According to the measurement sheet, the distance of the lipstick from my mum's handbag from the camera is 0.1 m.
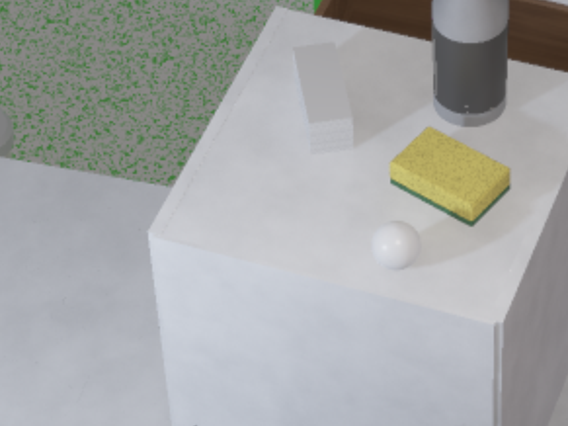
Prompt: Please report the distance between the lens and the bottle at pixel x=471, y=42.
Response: 2.07 m

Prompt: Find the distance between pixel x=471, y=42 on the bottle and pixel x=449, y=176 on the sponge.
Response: 0.11 m

